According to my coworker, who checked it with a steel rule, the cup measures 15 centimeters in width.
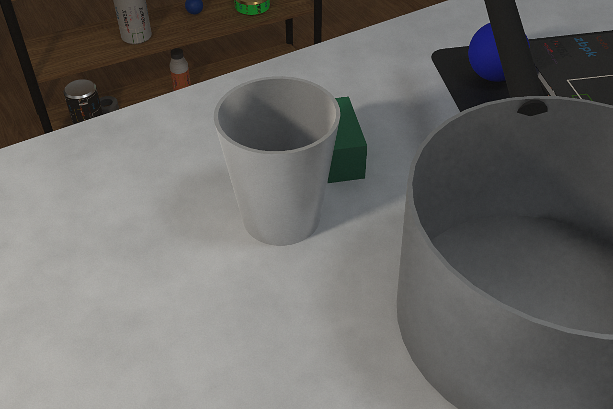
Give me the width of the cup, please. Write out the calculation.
True size = 15.0 cm (given)
No estimate is needed, so the answer is 15.0 cm.
